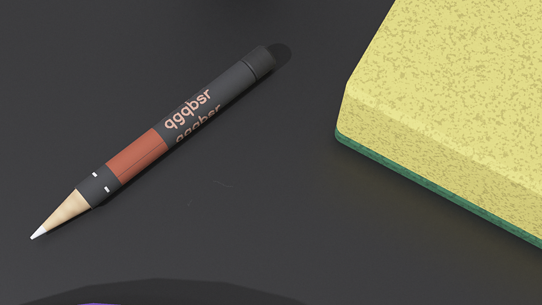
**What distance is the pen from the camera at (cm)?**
The camera is 24.3 cm from the pen.

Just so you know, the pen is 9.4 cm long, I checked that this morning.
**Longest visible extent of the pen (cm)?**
The stated value is 9.4 cm.

